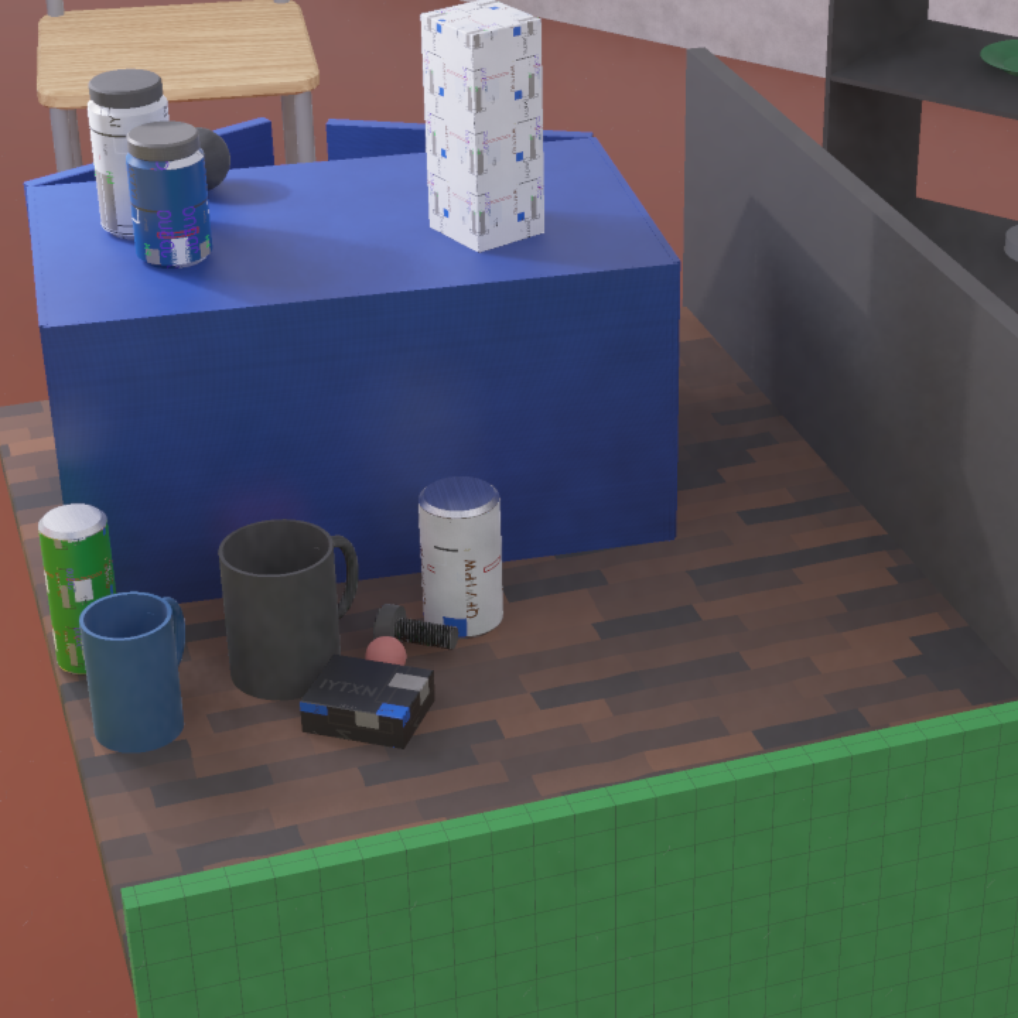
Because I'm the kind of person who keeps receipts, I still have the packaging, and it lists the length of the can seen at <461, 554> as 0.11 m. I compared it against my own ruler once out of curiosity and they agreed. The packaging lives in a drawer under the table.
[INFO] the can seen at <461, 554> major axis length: 0.11 m
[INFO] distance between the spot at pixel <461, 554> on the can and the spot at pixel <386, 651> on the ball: 0.08 m
